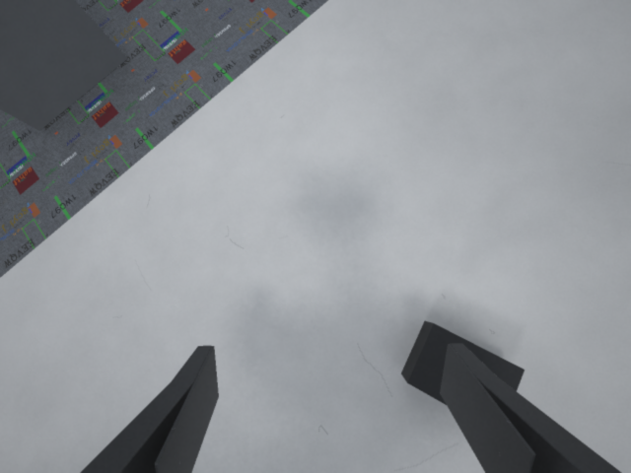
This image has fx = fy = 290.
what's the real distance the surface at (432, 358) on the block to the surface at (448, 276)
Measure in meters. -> 0.048 m
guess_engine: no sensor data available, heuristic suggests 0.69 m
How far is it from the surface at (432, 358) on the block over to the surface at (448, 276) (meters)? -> 0.048 m
